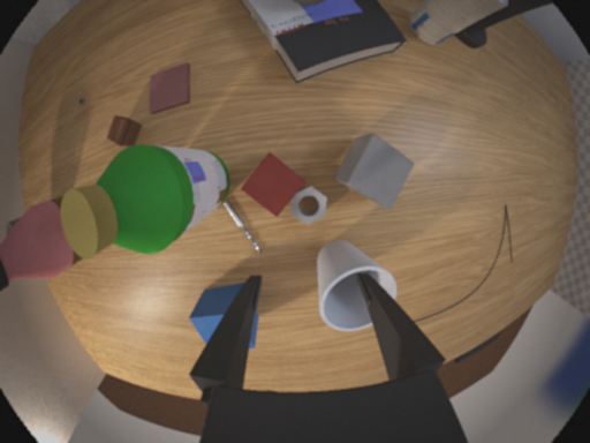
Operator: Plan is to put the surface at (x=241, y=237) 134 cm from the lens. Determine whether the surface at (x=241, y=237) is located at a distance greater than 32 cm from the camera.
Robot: no
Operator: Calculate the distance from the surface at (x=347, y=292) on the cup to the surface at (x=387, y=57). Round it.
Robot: 27 cm
